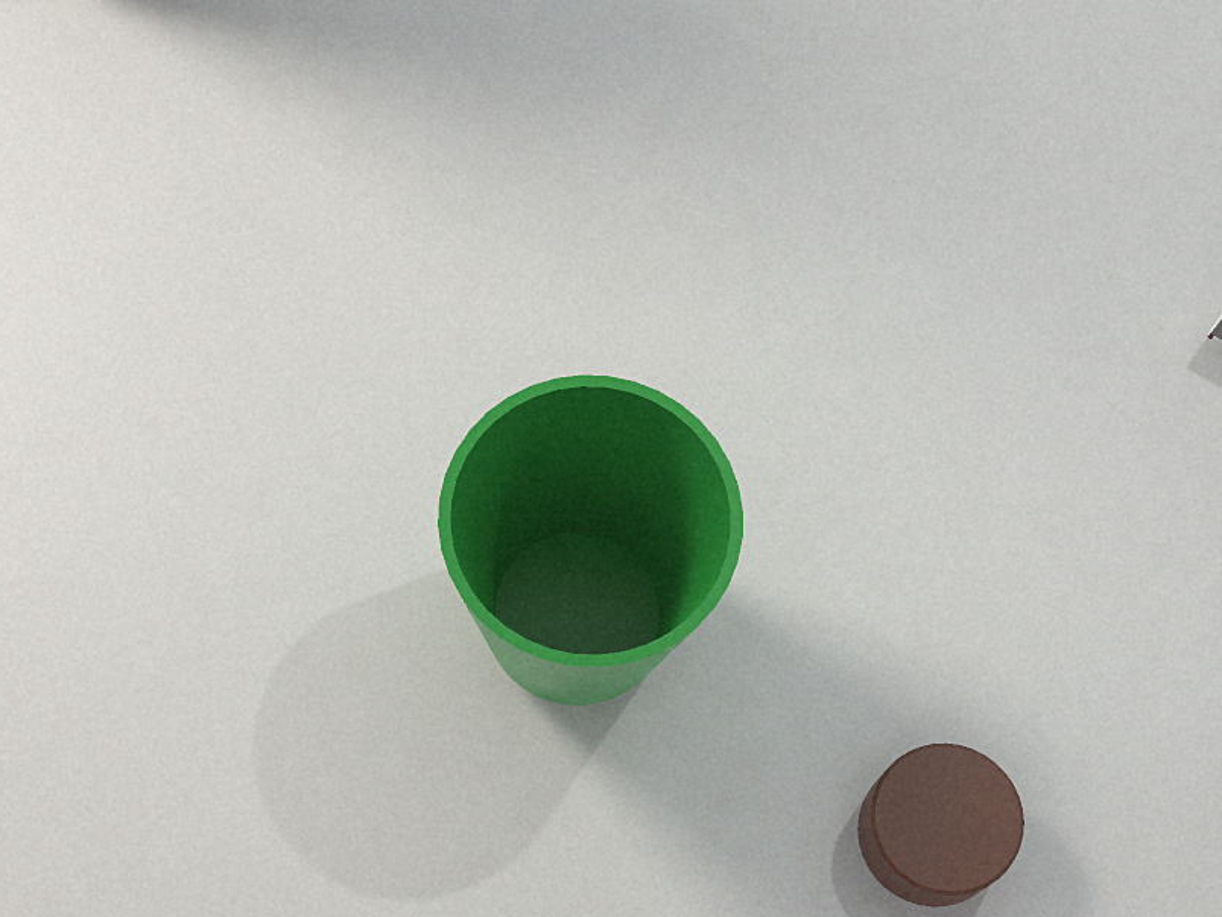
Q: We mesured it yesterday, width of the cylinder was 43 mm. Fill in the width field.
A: 43 mm
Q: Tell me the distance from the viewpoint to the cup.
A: 640 mm
